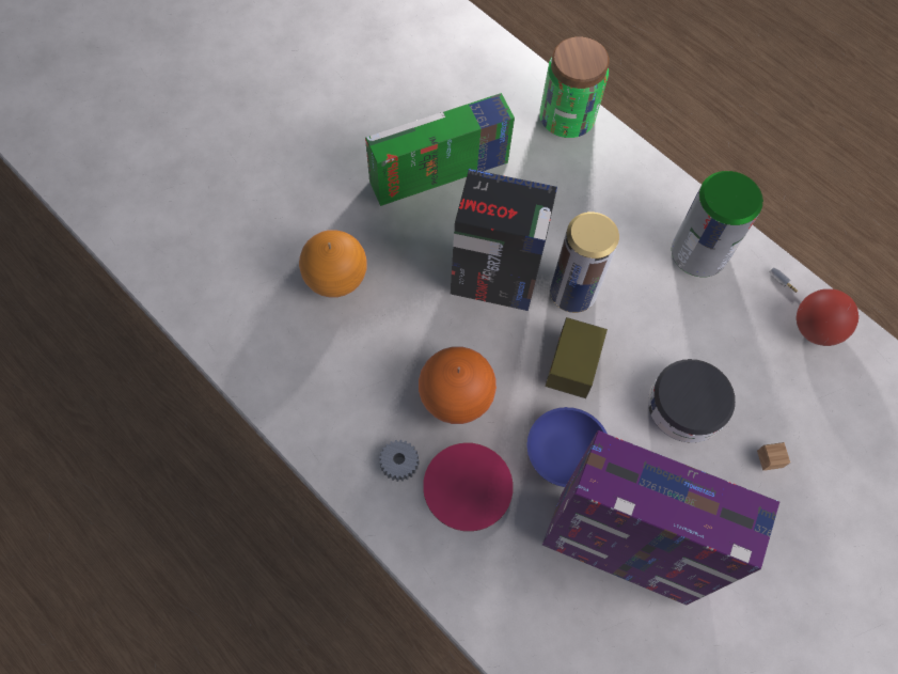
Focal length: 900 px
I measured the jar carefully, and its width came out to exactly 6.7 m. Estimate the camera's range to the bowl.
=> 95.1 cm
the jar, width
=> 6.7 m can't be right. It looks like about 6.7 cm.
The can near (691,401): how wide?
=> 8.9 cm
